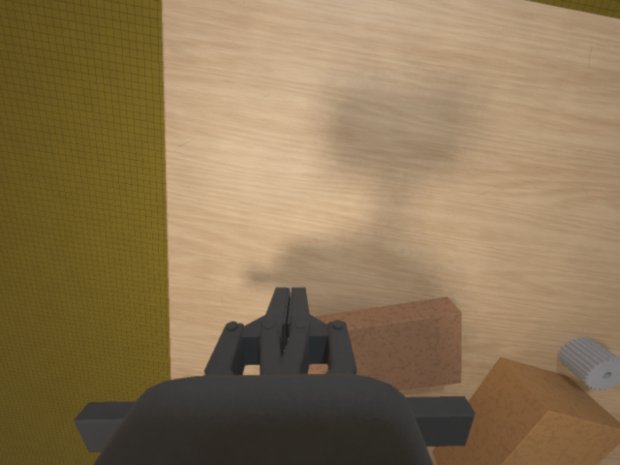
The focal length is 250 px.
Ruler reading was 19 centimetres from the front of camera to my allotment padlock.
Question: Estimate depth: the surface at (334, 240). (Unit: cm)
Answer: 18.4 centimetres

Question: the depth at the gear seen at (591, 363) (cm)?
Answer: 19 centimetres

